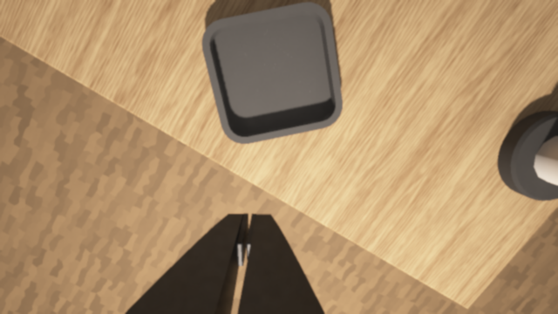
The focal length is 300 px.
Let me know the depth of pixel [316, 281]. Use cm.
Approximately 108.9cm

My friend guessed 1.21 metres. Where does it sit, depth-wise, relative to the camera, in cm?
Approximately 108.9cm

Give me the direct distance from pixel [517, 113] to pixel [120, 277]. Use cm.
Approximately 117.1cm

